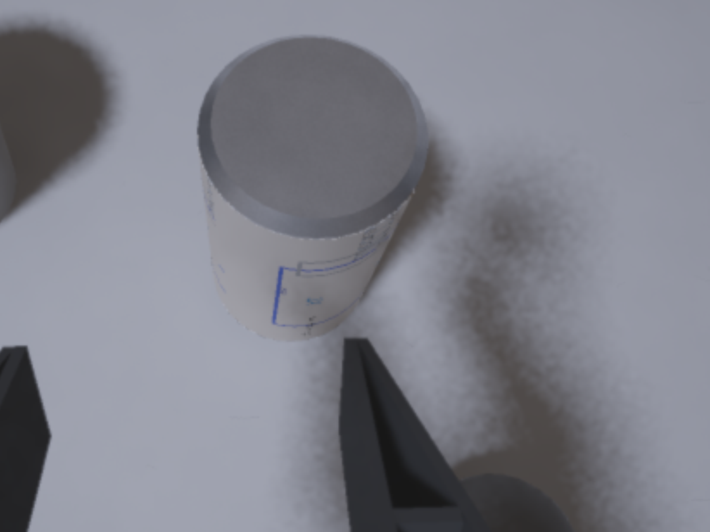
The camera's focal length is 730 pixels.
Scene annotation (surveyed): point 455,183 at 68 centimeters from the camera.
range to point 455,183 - 68 centimeters.
